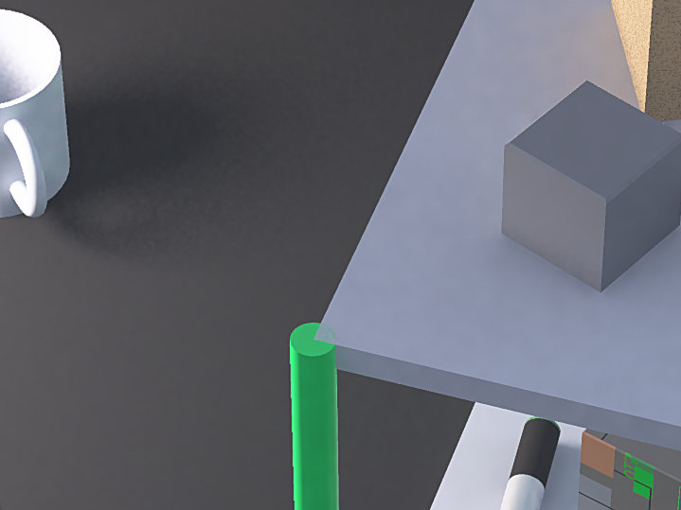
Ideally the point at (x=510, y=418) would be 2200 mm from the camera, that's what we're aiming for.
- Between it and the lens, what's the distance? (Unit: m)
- 1.77 m, roughly.
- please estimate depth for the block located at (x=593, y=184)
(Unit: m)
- I'd estimate 1.41 m.
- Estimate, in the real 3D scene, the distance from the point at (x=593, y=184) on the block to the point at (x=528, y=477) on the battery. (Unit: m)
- The distance is about 0.34 m.
